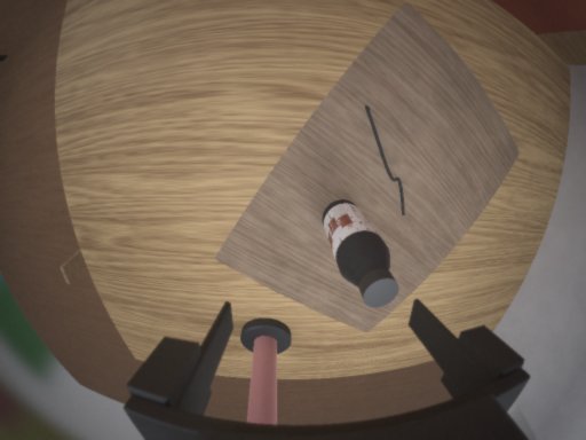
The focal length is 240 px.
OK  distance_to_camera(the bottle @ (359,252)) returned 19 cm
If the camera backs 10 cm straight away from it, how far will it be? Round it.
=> Going by the figure you gave, it's 29 cm.
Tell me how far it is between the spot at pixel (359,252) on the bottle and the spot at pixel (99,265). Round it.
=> I get 43 cm.
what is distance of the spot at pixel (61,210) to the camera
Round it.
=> The depth is 122 cm.
